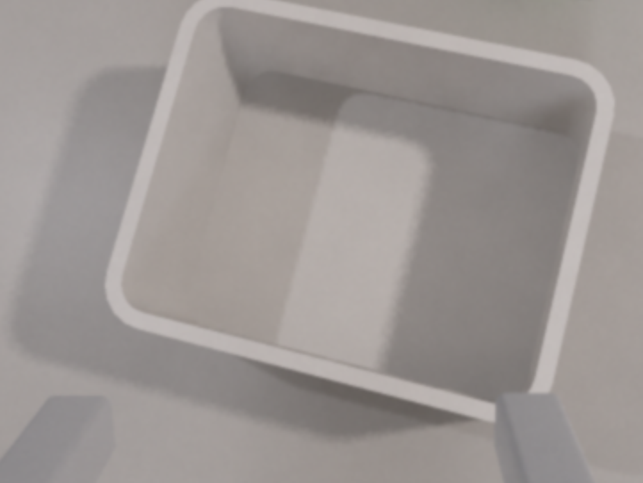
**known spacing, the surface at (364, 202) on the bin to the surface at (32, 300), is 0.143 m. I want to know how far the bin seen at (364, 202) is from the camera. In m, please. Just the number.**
0.353

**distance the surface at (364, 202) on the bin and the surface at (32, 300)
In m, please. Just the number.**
0.143

